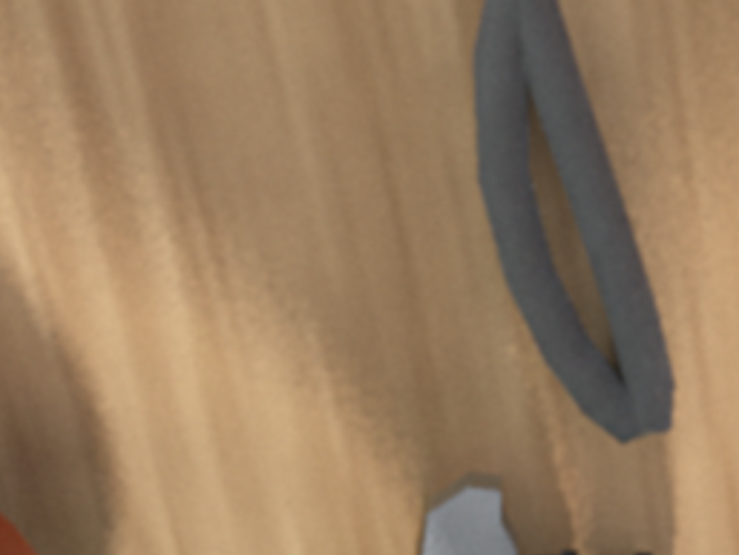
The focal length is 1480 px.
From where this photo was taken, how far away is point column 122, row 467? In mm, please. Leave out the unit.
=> 128
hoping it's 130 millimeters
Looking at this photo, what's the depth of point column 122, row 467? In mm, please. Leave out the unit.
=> 128
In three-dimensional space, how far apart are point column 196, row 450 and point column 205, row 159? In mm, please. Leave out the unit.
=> 26
